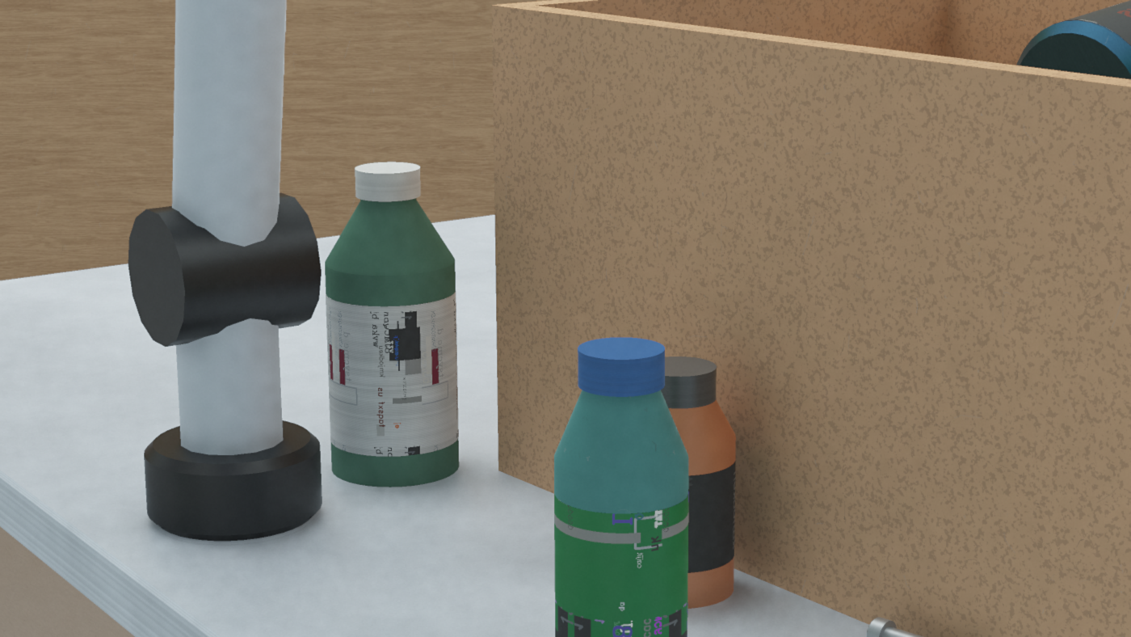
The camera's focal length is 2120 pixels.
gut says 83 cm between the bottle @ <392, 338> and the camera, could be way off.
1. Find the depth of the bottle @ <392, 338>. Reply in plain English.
About 96.6 cm.
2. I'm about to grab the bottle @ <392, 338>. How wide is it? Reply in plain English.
Roughly 6 cm.
